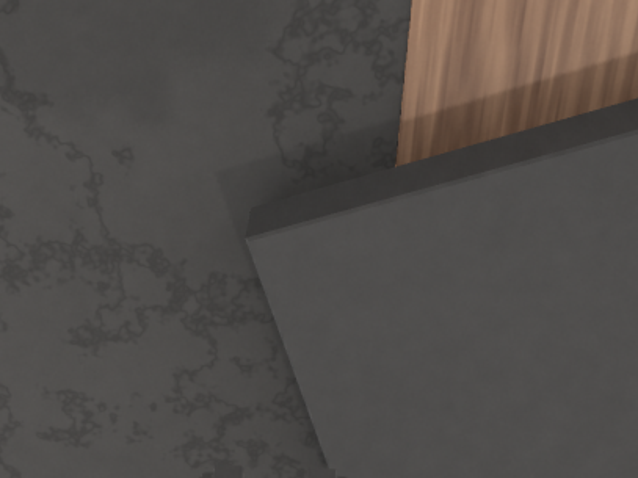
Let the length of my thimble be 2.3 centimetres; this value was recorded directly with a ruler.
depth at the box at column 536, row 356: 21.7 centimetres
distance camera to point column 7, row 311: 23.8 centimetres
